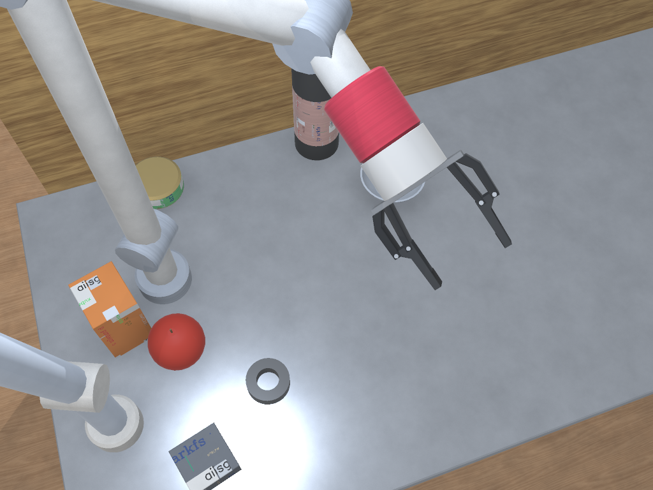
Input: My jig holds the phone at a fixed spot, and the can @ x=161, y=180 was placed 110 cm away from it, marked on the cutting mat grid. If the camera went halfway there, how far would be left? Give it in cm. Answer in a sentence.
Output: That would be 55 centimetres.
